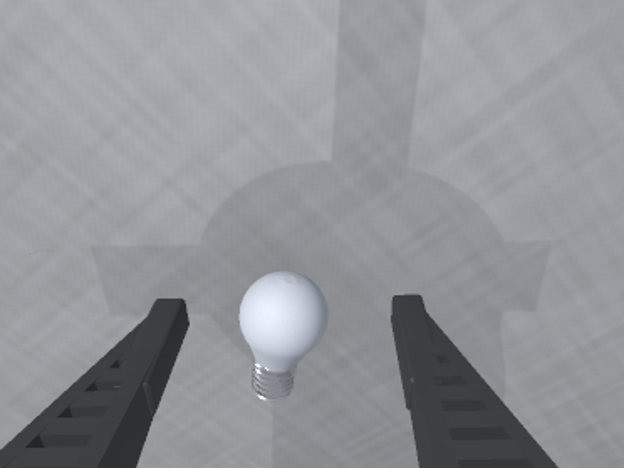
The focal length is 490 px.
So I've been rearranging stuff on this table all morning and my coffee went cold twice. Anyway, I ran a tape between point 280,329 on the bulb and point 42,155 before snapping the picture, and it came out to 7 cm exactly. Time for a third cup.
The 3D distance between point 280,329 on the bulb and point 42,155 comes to 7 cm.
